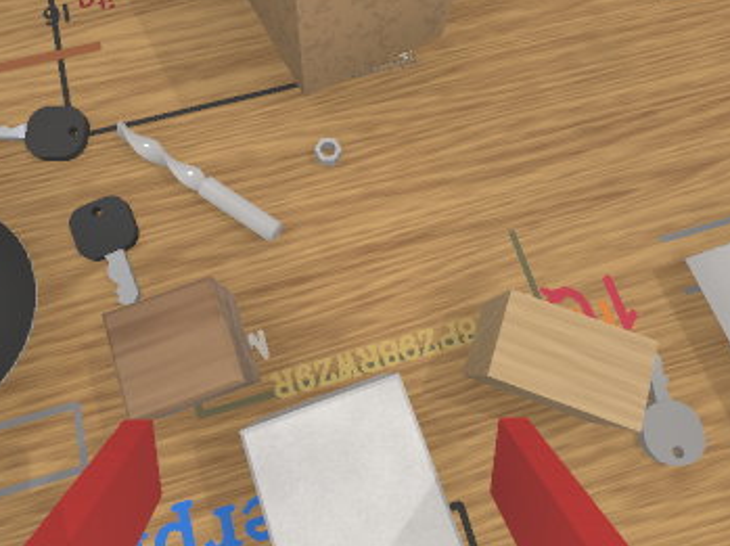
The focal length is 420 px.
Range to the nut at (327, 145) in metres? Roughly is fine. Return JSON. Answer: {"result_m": 0.17}
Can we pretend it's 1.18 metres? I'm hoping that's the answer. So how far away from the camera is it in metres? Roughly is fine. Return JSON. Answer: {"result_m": 0.17}
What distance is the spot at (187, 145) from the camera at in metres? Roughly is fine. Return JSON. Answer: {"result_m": 0.17}
